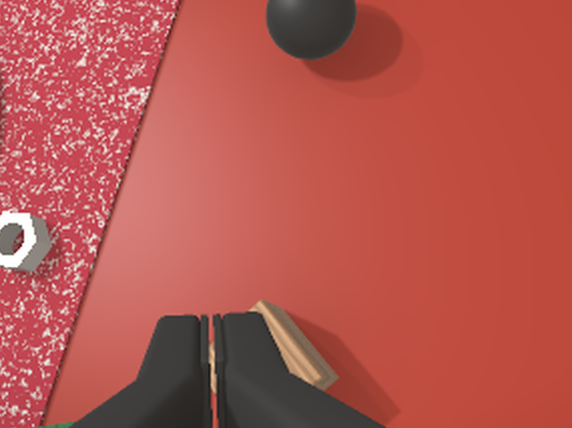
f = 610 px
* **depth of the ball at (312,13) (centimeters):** 25
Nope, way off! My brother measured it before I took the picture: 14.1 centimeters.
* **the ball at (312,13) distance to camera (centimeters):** 14.1
